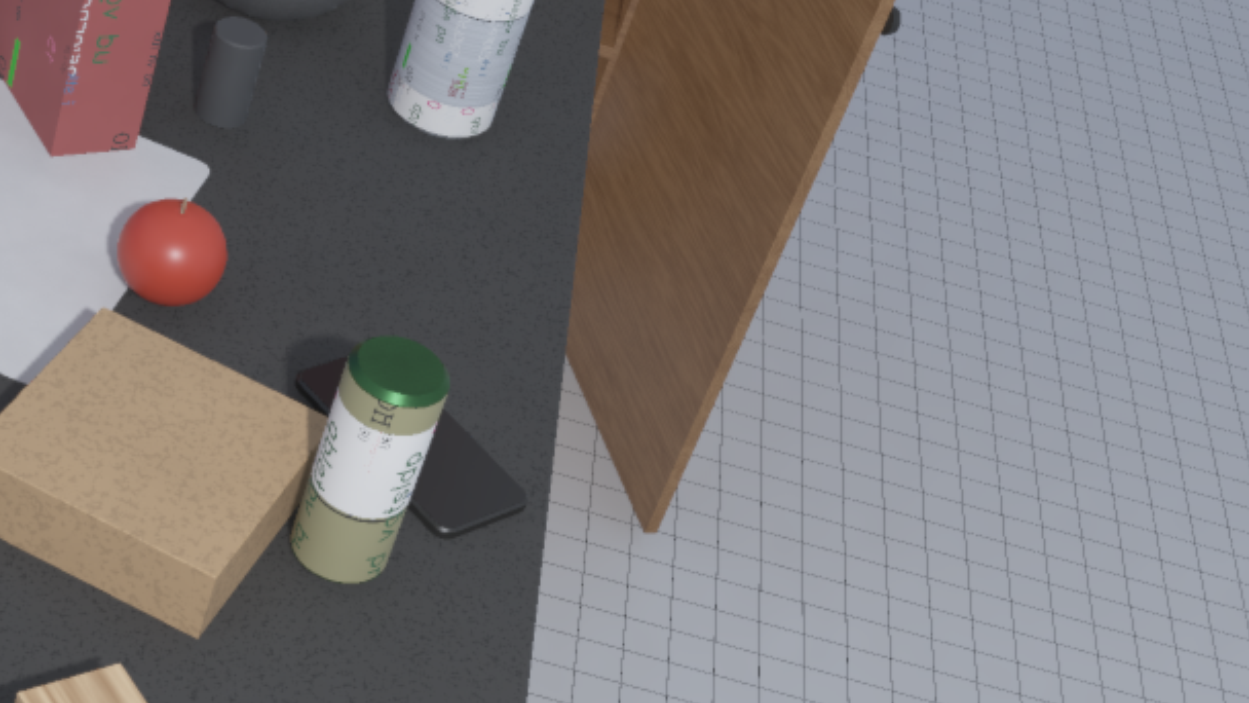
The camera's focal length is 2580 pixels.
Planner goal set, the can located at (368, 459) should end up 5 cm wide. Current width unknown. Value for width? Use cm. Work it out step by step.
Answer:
Distance from the camera ≈ 130.4 cm
Edge pixels: (321, 444), (417, 475)
Apparent span = √((417 − 321)² + (475 − 444)²) = 101 px
Physical span = distance from the camera × apparent span ÷ focal length = 130.4 × 101 ÷ 2580 = 5.1 cm
